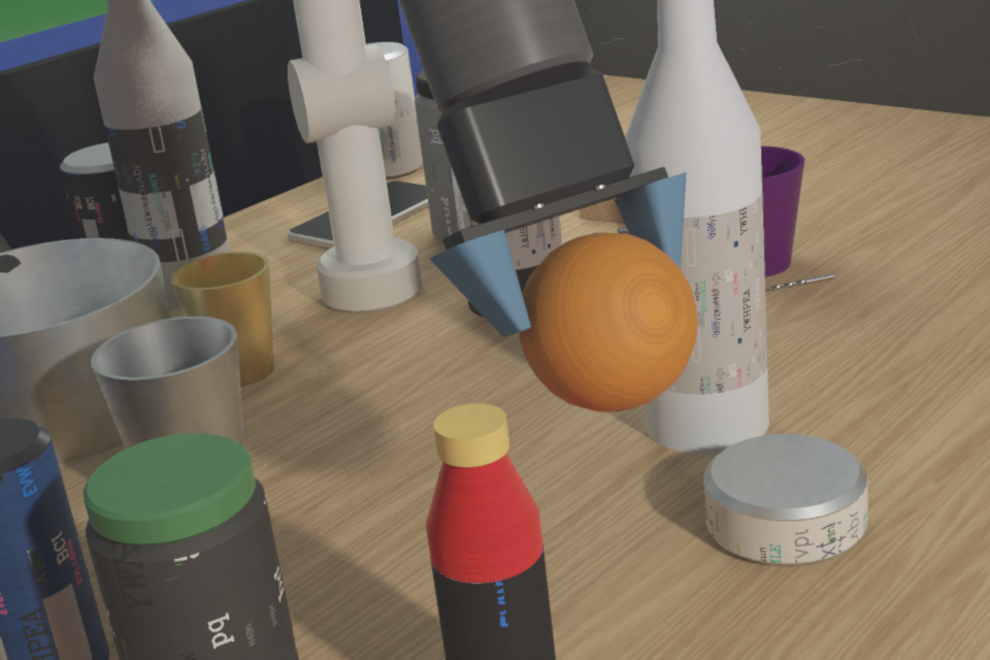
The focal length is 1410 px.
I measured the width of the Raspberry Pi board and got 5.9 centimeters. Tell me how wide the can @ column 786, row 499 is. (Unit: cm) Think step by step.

Depth ~ 72.9 cm
Endpoints: (704, 500), (866, 500)
Size in pixels = 866 - 704 = 162 px
Actual size = depth * size in pixels / focal length = 72.9 * 162 / 1410 = 8.4 cm
